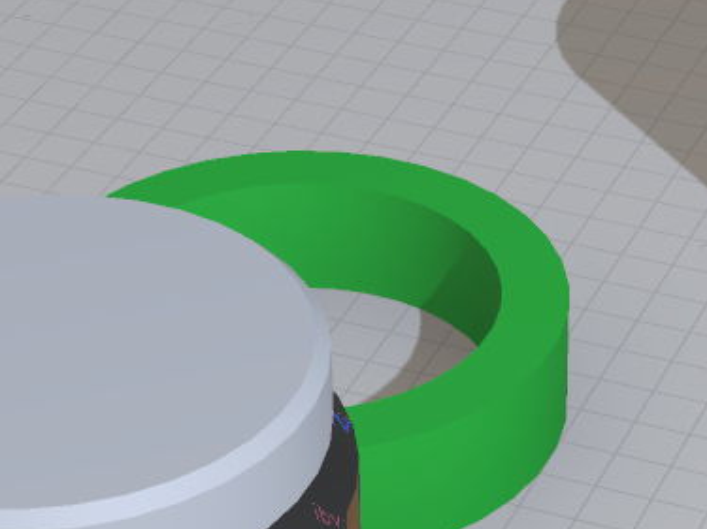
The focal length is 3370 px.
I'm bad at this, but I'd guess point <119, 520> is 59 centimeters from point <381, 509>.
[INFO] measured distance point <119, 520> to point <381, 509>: 17.9 centimeters
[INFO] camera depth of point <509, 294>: 61.5 centimeters
